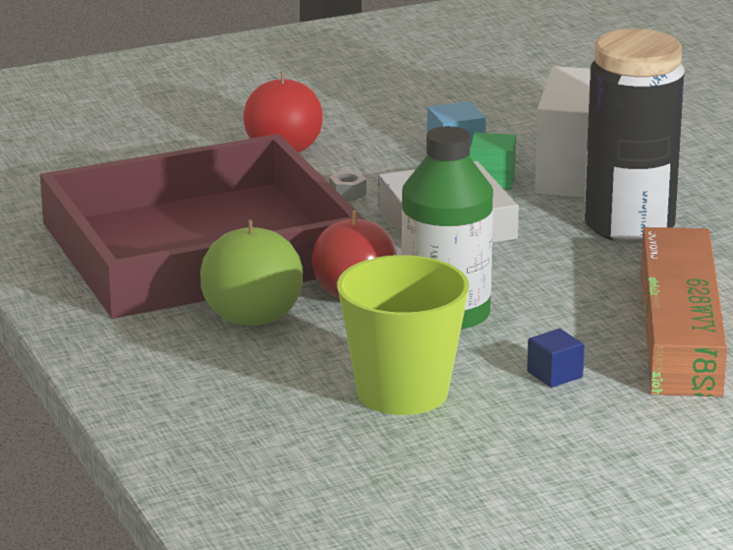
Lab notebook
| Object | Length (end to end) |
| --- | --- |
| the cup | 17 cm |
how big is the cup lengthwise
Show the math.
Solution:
True size = 17.0 cm, as given
There's nothing to calculate: the length is 17.0 cm.
